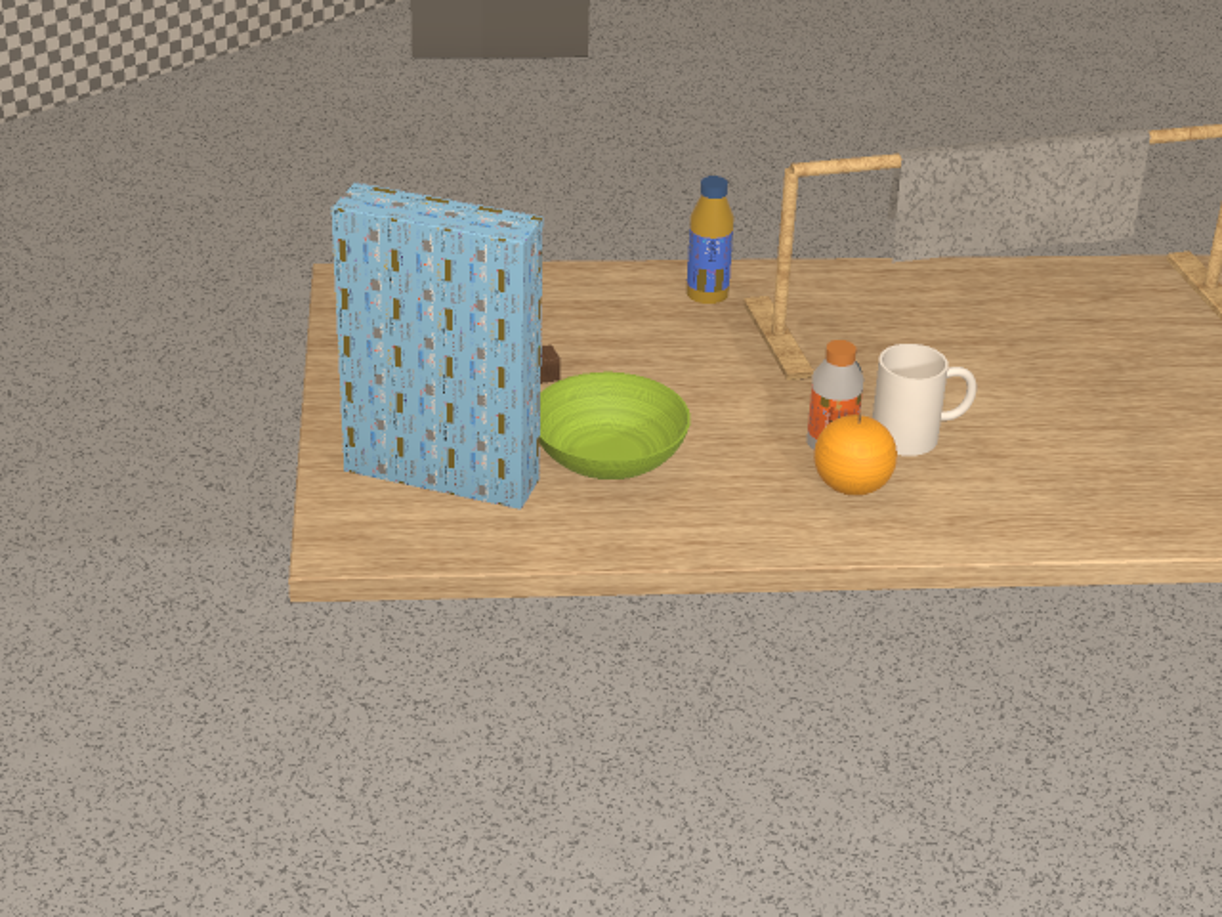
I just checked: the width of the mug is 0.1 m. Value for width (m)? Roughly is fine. 0.1
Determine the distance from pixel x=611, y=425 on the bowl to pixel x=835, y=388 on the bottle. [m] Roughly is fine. 0.3
